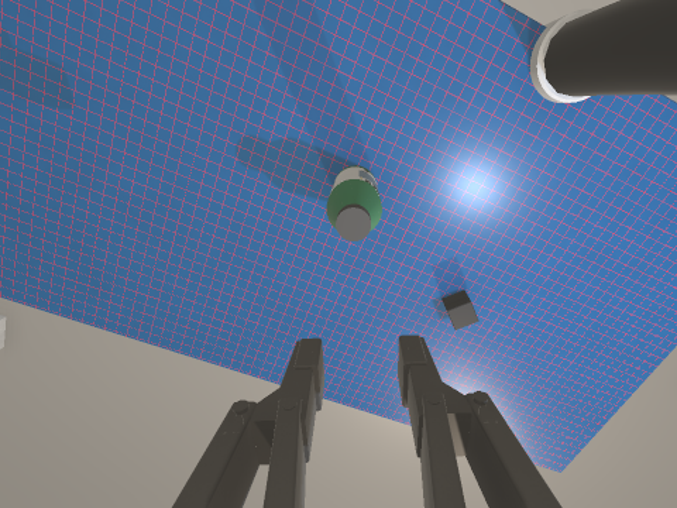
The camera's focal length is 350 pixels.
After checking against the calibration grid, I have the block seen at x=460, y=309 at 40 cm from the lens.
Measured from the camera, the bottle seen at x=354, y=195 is 27 cm away.
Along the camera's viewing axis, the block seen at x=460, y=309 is 40 cm out.
